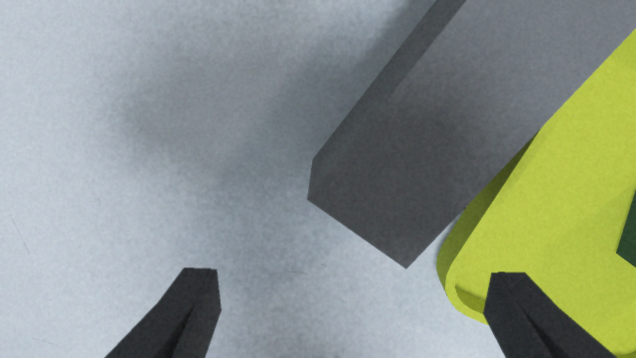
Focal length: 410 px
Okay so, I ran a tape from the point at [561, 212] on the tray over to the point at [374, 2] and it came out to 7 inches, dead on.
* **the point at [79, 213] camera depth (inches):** 11
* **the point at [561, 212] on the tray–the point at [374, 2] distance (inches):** 7
